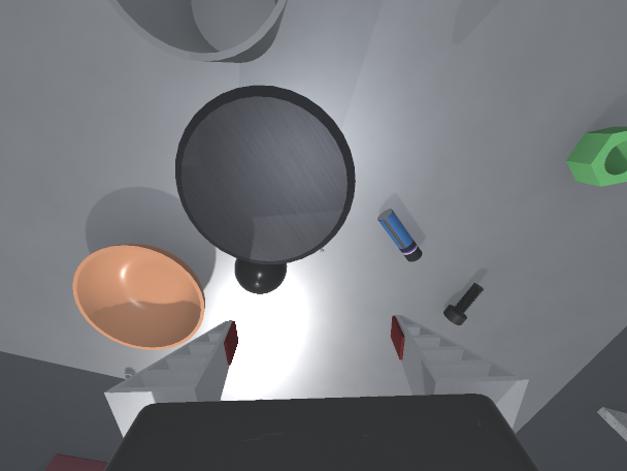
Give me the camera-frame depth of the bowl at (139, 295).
approximately 24.9 cm
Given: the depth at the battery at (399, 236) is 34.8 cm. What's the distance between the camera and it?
34.8 cm
